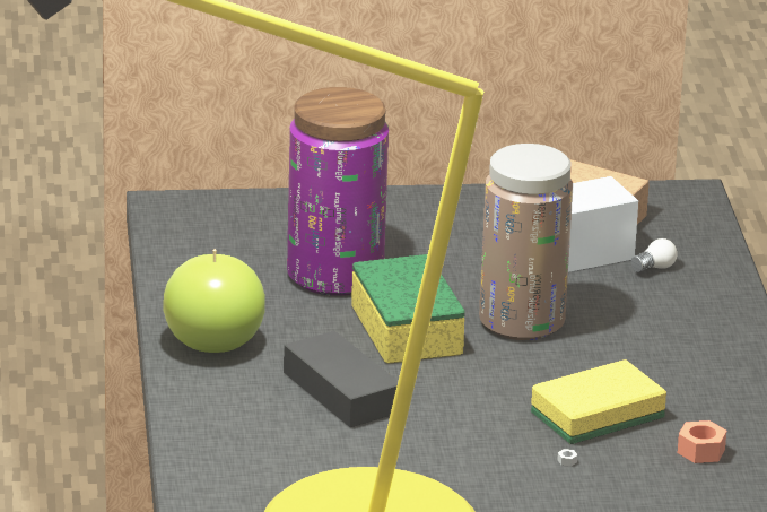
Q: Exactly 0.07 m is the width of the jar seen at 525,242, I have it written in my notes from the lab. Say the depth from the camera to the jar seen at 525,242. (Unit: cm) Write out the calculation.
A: True size = 7.0 cm (from the question)
Edges: (483, 239), (569, 244)
Size in the image = √((569 - 483)² + (244 - 239)²) = 86 px
Focal length ≈ 3730 px
Distance from the camera = focal length · true size / size in the image = 3730 · 7.0 / 86 = 303.6 cm
